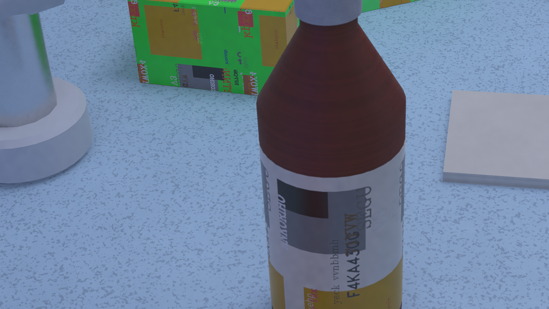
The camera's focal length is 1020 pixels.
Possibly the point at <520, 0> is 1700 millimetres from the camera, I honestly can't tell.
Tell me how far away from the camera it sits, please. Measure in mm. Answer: 850 millimetres
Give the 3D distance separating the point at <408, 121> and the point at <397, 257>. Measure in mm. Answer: 215 millimetres
